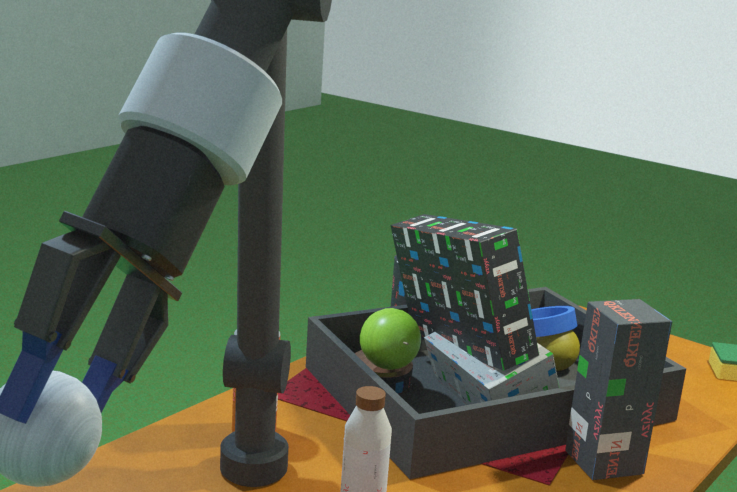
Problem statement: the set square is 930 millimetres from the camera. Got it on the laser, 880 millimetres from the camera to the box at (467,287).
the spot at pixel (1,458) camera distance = 336 millimetres
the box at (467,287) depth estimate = 880 millimetres
